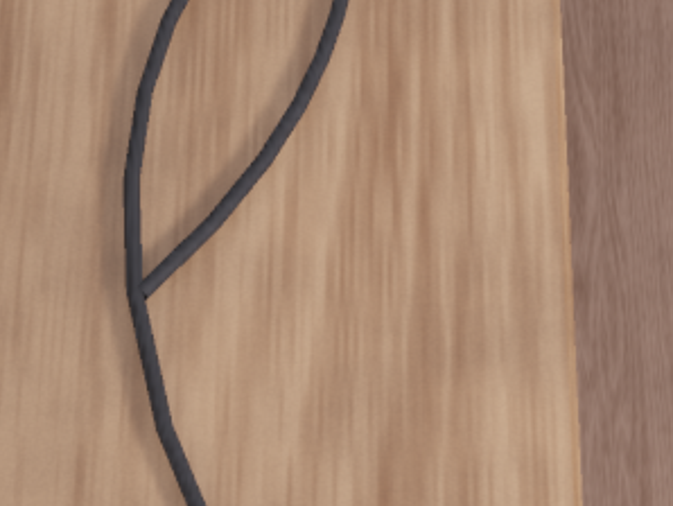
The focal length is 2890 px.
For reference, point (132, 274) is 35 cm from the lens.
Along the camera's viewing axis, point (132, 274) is 35 cm out.
